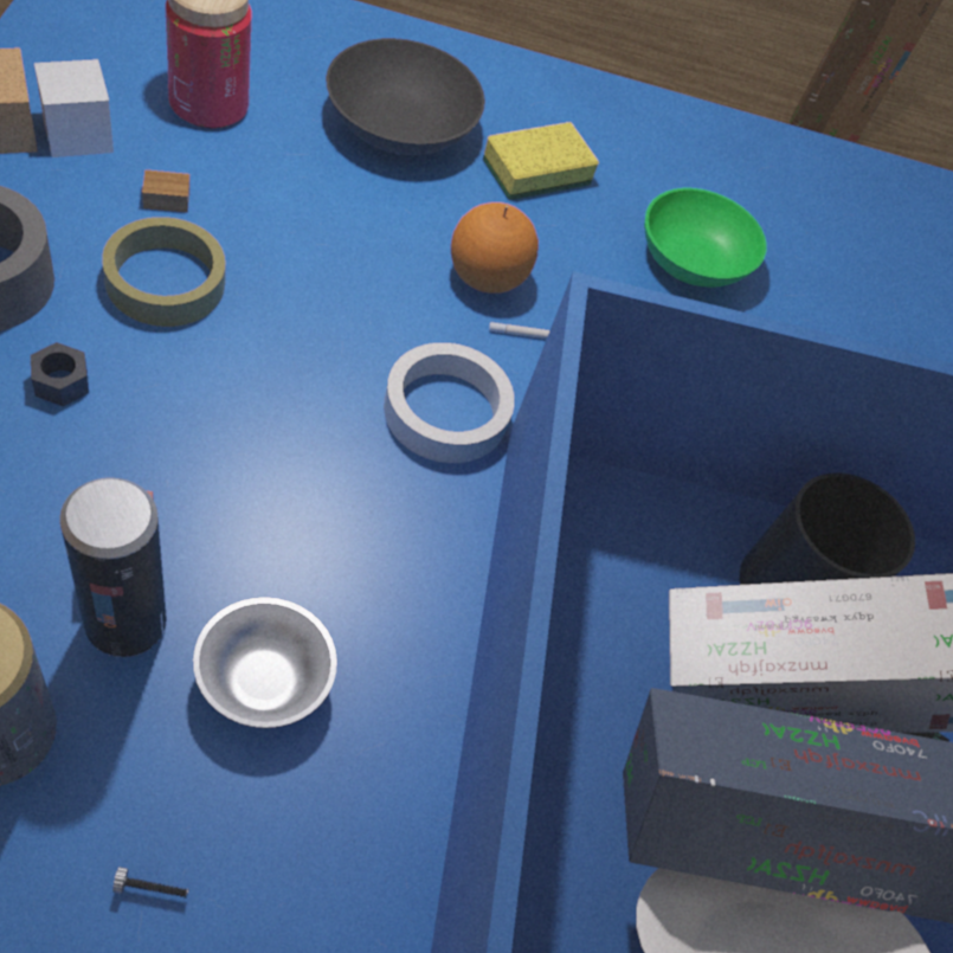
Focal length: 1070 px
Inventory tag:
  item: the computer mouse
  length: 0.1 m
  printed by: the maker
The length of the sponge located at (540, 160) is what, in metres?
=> 0.095 m
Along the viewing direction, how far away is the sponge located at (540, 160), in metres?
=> 0.957 m
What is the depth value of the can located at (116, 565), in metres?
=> 0.589 m
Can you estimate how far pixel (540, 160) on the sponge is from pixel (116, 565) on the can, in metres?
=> 0.594 m
